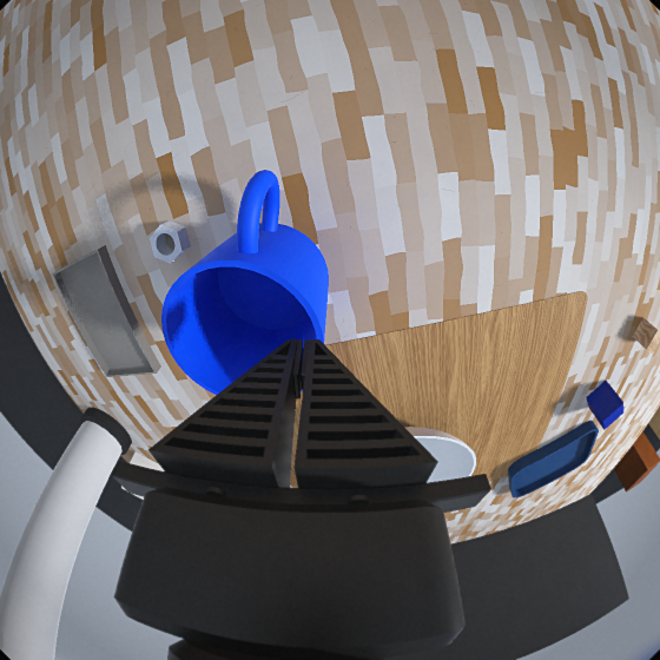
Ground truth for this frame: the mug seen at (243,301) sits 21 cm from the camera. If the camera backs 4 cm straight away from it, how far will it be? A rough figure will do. 25 cm
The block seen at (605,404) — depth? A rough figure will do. 24 cm
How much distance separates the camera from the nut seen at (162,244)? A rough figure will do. 18 cm
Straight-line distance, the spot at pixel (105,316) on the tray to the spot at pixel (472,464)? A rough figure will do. 42 cm
